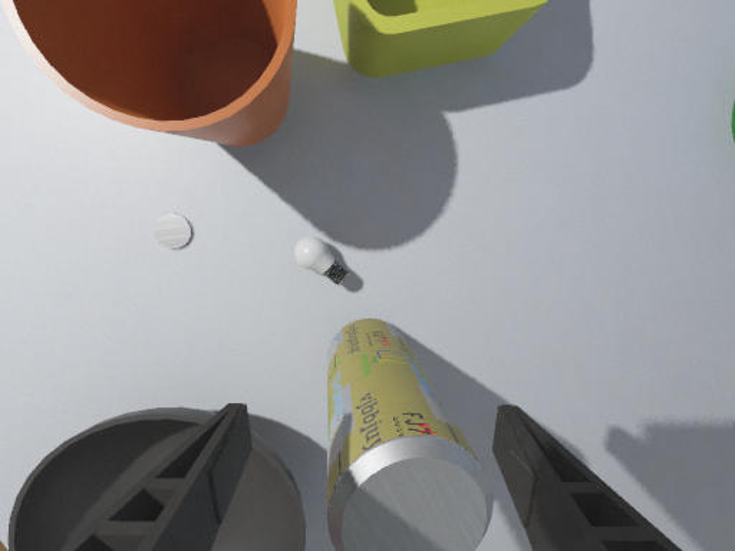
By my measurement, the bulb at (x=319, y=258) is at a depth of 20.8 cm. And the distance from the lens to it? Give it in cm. 20.8
